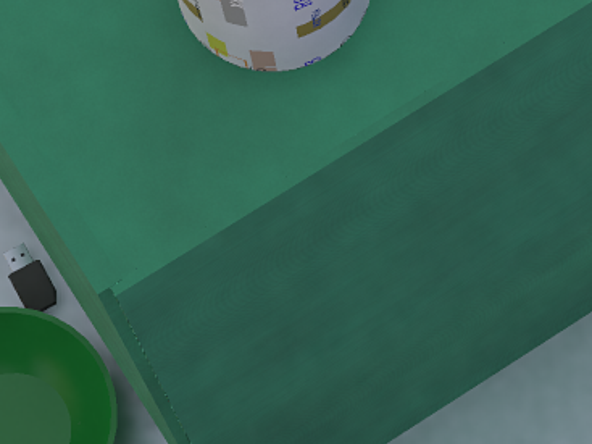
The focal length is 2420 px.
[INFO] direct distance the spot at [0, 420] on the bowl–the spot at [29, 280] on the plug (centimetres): 7.4
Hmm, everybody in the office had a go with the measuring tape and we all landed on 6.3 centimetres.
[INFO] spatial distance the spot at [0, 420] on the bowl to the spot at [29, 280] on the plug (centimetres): 6.3
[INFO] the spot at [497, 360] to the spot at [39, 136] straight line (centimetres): 38.3
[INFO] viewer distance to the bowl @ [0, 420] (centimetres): 105.4
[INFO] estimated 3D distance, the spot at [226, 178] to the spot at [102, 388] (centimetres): 36.8
